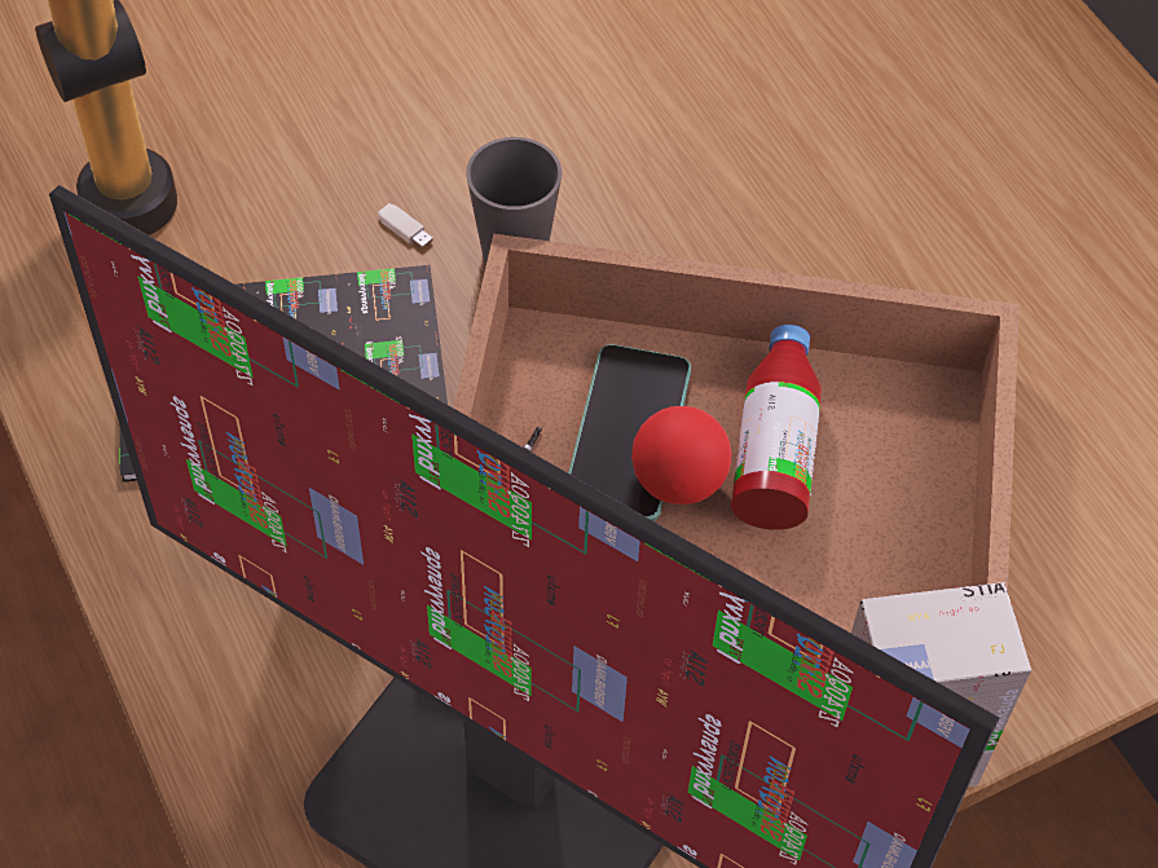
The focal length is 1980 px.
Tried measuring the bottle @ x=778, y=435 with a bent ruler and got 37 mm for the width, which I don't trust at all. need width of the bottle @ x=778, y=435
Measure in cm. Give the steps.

Depth ≈ 144.7 cm
Endpoints: (742, 422), (816, 431)
Apparent size = √((816 − 742)² + (431 − 422)²) = 75 px
Physical size = depth × apparent size ÷ focal length = 144.7 × 75 ÷ 1980 = 5.5 cm
